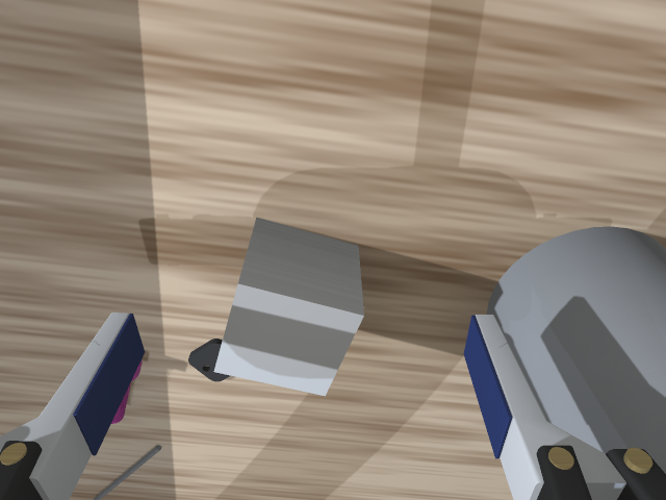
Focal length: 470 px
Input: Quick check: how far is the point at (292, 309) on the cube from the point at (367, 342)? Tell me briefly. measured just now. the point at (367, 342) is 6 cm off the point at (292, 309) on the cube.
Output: 6 cm
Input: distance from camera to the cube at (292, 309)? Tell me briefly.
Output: 12 cm.
